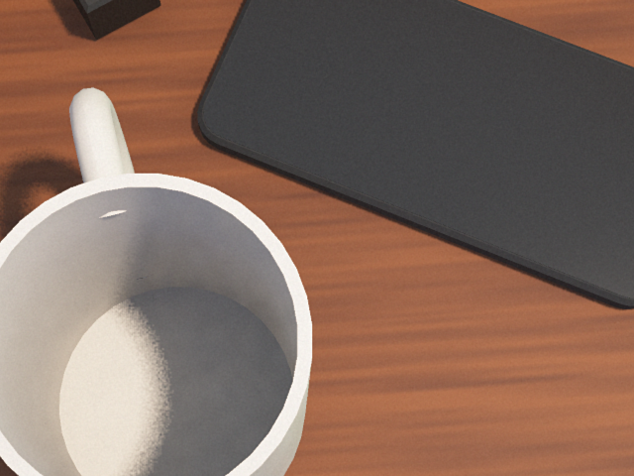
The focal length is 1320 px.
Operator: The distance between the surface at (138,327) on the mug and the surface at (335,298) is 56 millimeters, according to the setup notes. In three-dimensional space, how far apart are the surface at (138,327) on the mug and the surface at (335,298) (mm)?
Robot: 56 millimeters
